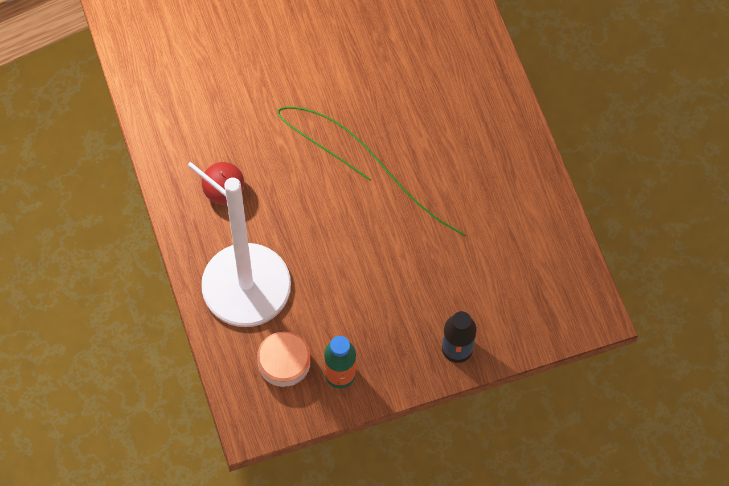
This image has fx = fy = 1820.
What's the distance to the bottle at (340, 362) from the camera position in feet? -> About 9.3 feet.
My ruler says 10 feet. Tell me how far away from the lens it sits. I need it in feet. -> 10 feet.
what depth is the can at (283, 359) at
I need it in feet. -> About 10.3 feet.
